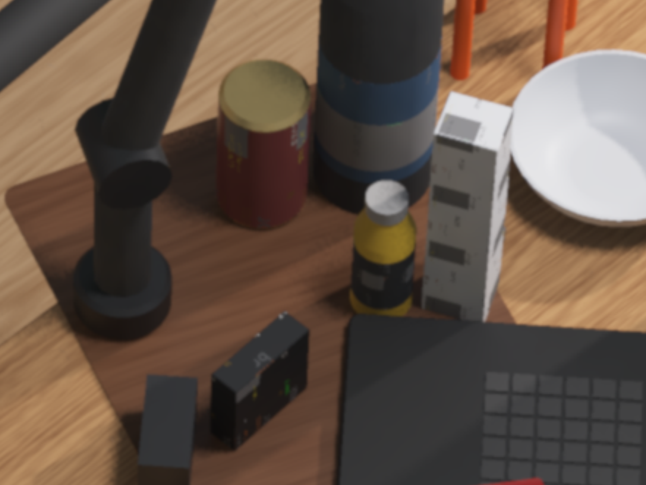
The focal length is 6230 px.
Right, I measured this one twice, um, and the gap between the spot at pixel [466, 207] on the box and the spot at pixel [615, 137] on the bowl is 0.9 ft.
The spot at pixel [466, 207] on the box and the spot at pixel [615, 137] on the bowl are 0.9 ft apart.
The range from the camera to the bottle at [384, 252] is 16.3 ft.
